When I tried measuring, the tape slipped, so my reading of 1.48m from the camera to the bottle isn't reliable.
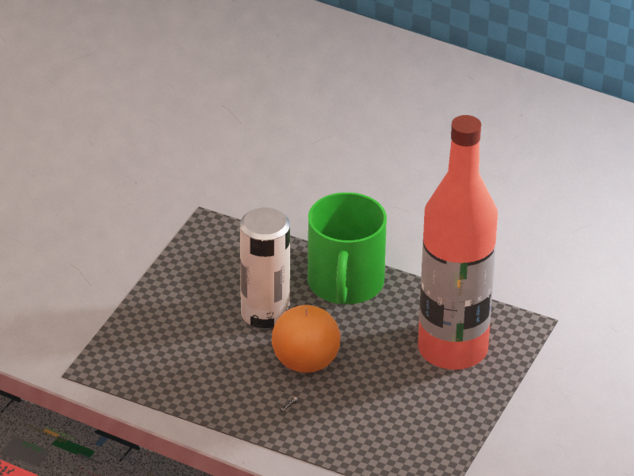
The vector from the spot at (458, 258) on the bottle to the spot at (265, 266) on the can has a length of 0.22m.
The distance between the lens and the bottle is 2.69m.
